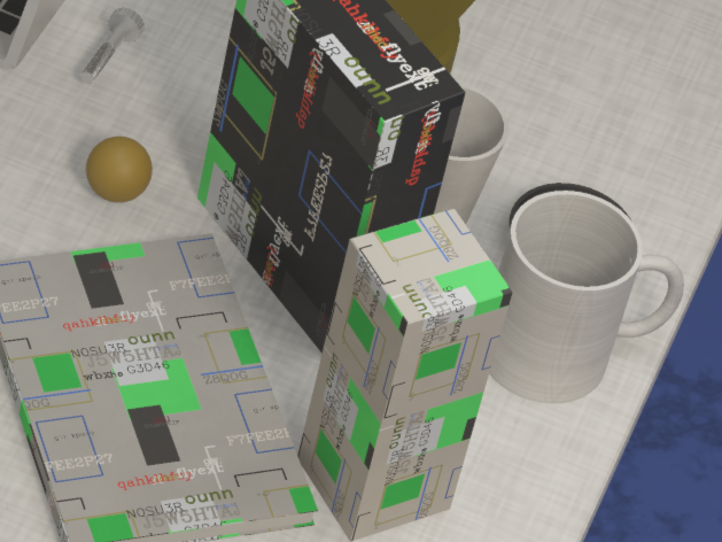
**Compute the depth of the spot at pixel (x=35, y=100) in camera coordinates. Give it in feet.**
8.8 feet

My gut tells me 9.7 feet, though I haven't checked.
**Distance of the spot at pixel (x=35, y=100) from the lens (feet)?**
8.8 feet

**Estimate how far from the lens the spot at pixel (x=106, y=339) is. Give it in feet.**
8.3 feet

